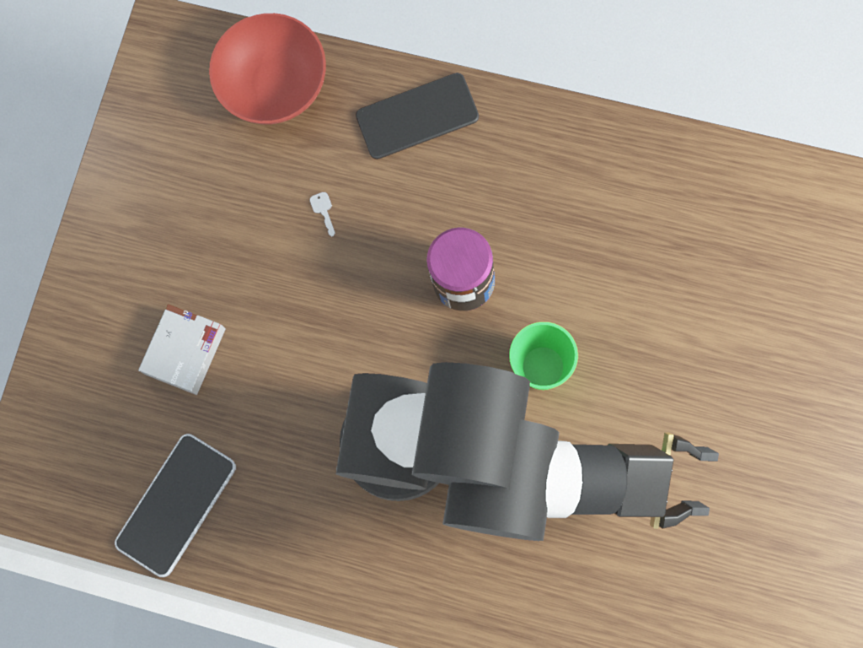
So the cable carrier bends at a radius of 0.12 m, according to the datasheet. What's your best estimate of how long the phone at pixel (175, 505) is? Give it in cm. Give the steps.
Depth ≈ 159.0 cm
Endpoints: (138, 563), (212, 447)
Size in the image = √((212 - 138)² + (563 - 447)²) = 138 px
Focal length ≈ 1360 px
Real size = depth · size in the image / focal length = 159.0 · 138 / 1360 = 16.1 cm
